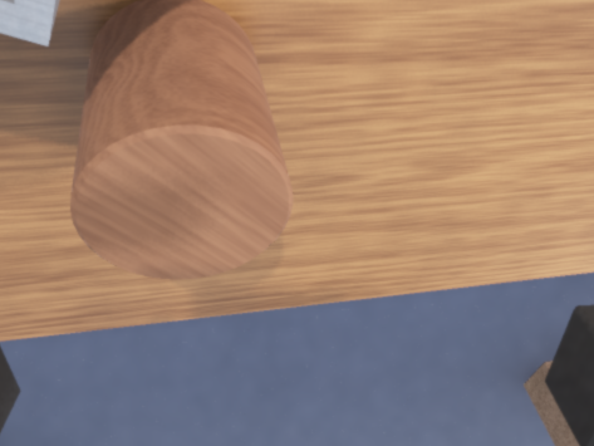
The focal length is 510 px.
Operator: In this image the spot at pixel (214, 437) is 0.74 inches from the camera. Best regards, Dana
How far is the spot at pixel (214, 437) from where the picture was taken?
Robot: I think there's been a mix-up: it looks like 98.1 inches, not 0.74 inches.
